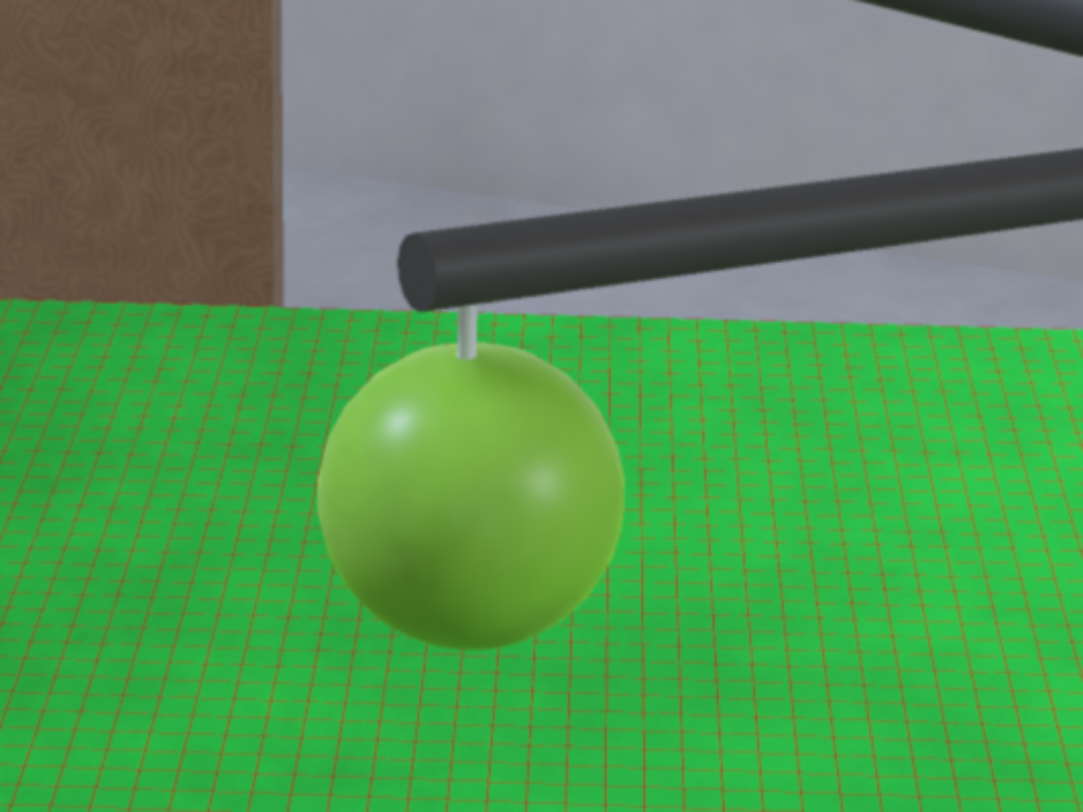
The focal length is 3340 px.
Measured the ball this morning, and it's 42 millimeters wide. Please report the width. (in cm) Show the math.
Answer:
Real size: about 4.2 cm (from the question)
No estimate is needed, so the answer is 4.2 cm.
